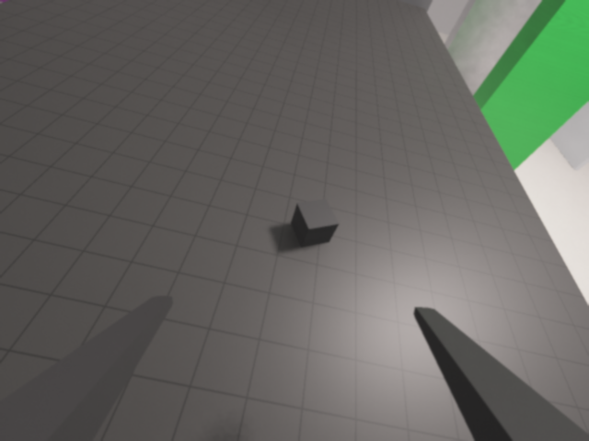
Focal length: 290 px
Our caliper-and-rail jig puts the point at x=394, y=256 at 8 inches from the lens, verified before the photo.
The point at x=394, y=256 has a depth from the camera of 8 inches.
